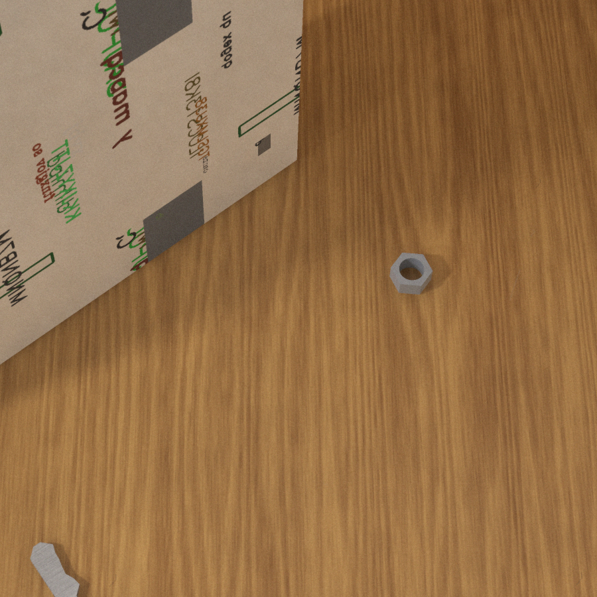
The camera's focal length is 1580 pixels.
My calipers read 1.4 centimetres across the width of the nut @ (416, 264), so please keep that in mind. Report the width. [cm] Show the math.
True span ≈ 1.4 cm (from the question)
There's nothing to calculate: the width is 1.4 cm.
